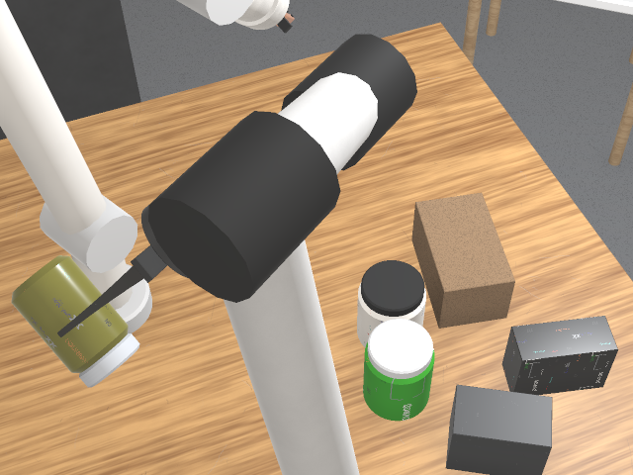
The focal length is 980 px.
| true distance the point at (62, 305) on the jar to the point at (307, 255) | 31.9 centimeters |
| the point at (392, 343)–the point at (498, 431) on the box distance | 15.1 centimeters |
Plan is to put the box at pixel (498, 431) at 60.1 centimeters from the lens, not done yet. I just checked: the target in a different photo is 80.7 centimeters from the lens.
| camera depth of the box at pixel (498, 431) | 106.4 centimeters |
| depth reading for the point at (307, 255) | 54.5 centimeters |
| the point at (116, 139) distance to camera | 147.4 centimeters |
